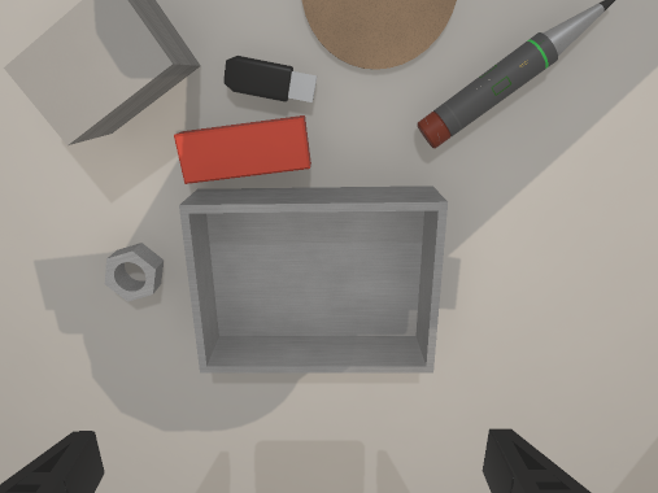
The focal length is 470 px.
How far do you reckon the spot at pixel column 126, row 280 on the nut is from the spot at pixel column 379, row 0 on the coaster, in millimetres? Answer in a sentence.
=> The distance from the spot at pixel column 126, row 280 on the nut to the spot at pixel column 379, row 0 on the coaster is 235 millimetres.
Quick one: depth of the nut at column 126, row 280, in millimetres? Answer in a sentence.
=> The distance between the lens and the nut at column 126, row 280 is 316 millimetres.
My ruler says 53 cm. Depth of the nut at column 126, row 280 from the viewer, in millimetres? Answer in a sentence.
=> The nut at column 126, row 280 is at a depth of 530 millimetres.
